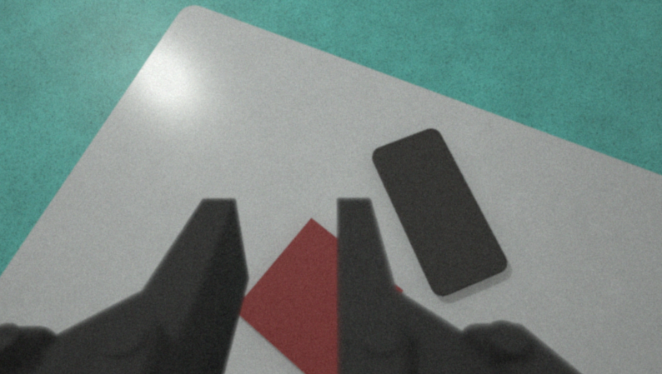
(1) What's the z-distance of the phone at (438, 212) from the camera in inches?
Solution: 13.9 inches
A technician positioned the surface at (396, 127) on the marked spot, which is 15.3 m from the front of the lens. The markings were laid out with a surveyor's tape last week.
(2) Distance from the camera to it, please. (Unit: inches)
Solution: I think there's been a mix-up: it looks like 15.3 inches, not 15.3 m.
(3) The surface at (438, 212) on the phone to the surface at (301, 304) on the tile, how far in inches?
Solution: 5.7 inches
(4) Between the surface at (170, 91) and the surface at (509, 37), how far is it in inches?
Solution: 14.2 inches
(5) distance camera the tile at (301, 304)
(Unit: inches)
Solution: 13.1 inches
